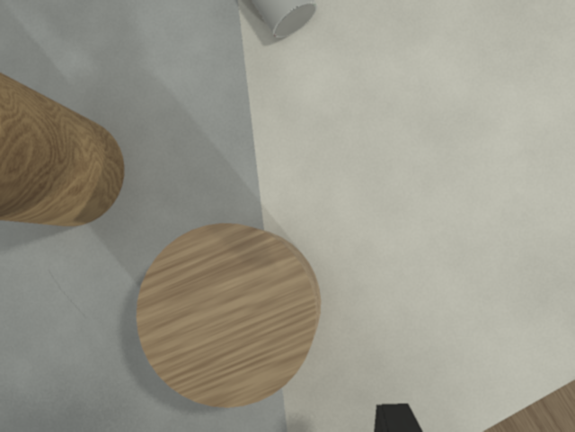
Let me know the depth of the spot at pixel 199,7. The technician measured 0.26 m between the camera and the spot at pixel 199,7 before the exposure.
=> 0.26 m
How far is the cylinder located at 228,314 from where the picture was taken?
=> 0.203 m
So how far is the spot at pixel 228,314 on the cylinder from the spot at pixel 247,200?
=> 0.065 m
